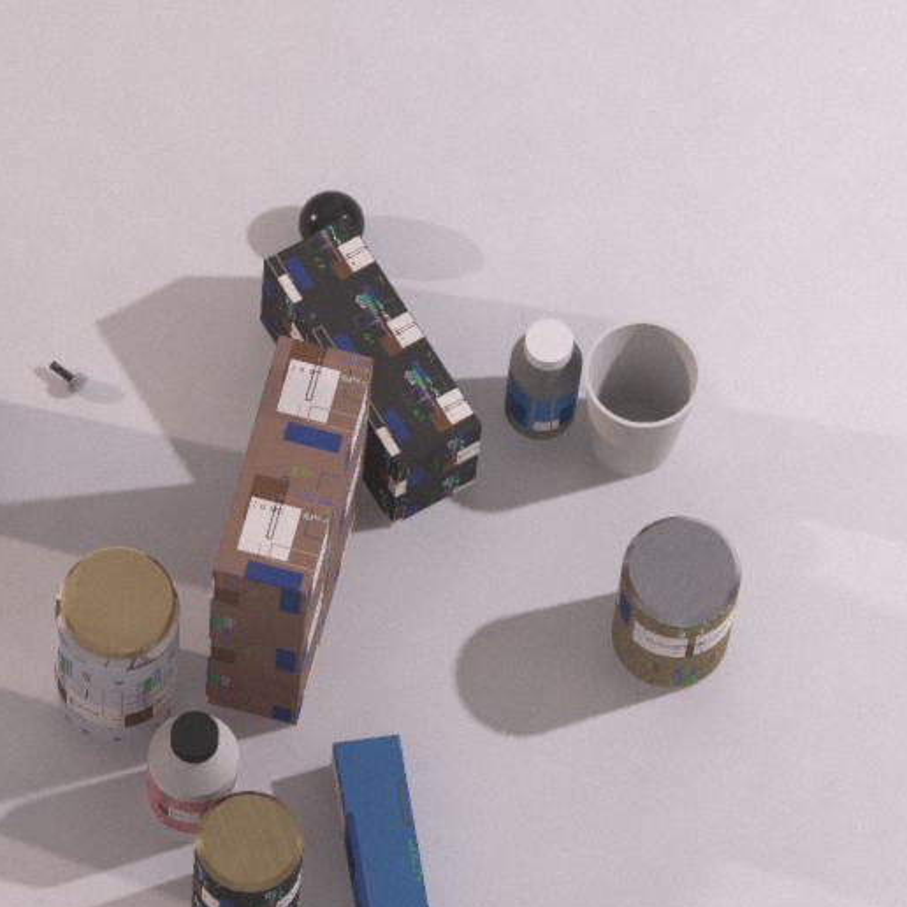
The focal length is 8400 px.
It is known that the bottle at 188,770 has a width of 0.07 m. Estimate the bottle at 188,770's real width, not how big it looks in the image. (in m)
0.07 m
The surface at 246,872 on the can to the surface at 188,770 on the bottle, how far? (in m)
0.12 m
